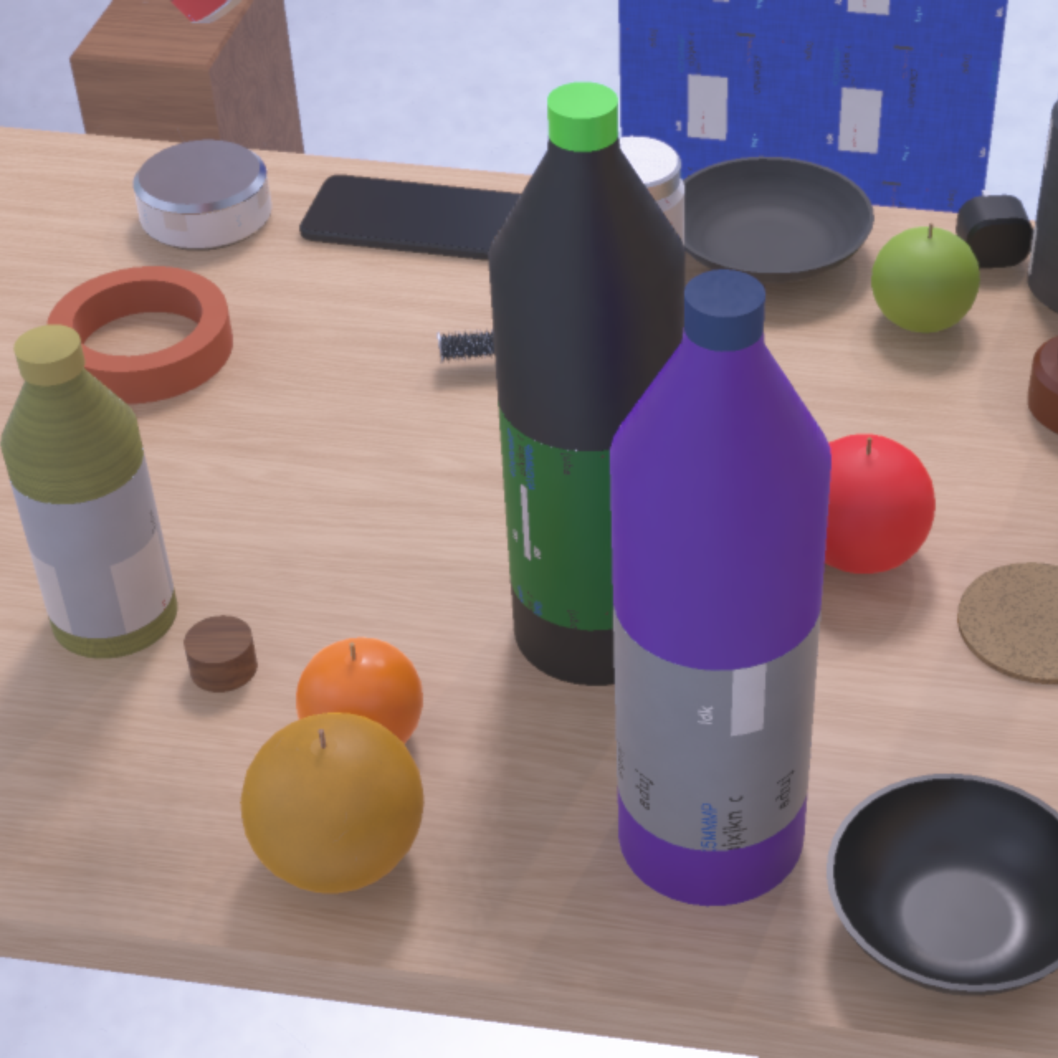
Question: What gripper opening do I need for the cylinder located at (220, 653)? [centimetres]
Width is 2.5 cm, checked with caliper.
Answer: 2.5 centimetres.

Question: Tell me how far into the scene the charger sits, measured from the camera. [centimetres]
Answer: 98.1 centimetres.

